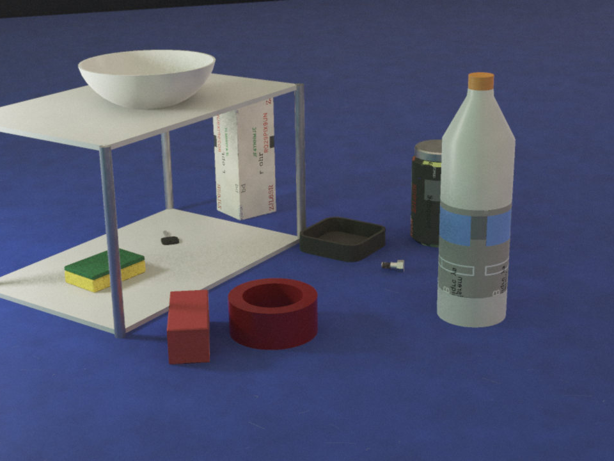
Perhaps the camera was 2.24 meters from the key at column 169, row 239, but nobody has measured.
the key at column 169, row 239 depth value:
1.61 meters
